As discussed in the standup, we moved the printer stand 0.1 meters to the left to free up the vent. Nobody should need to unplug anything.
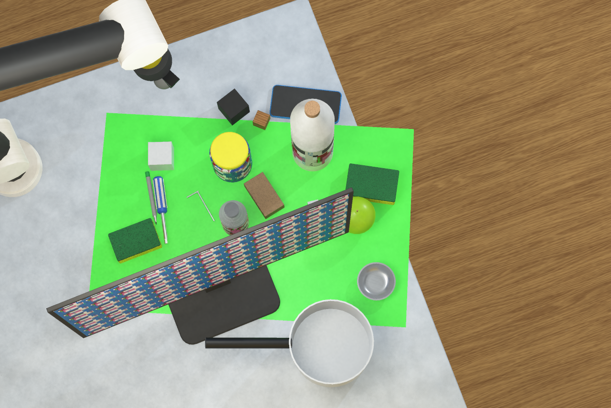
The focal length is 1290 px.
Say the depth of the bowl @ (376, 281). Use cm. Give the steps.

Physical span ~ 8.0 cm
Opposite edges: (357, 281), (395, 281)
Span in the image = 395 - 357 = 38 px
Distance = focal length * physical span / span in the image = 1290 * 8.0 / 38 = 271.6 cm
